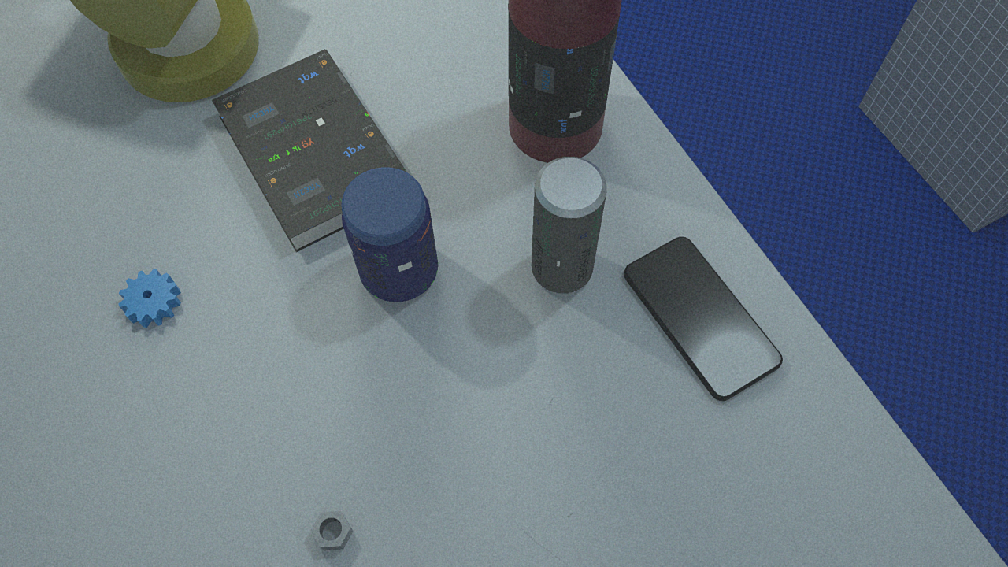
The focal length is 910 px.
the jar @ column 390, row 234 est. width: 6.5 centimetres
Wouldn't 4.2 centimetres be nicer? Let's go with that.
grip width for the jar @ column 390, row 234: 6.5 centimetres
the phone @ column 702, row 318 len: 13.9 centimetres
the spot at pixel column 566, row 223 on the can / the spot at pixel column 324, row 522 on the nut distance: 28.7 centimetres
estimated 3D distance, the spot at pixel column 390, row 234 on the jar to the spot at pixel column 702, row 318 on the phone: 27 centimetres
